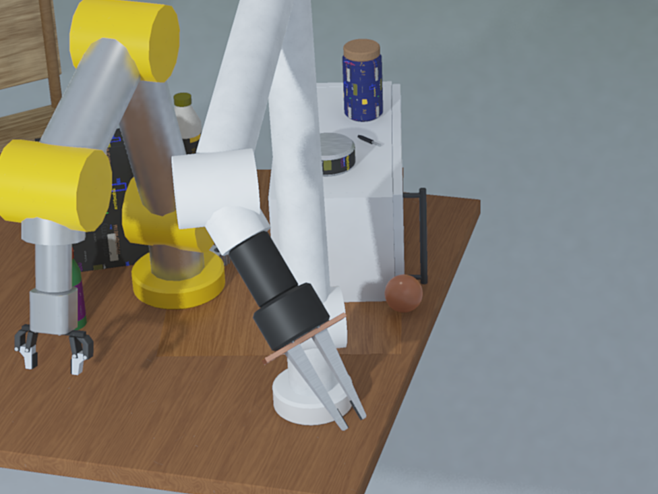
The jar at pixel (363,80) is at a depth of 2.9m.
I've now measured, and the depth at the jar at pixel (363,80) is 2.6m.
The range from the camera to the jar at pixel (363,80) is 2.6m.
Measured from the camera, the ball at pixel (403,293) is 2.5m away.
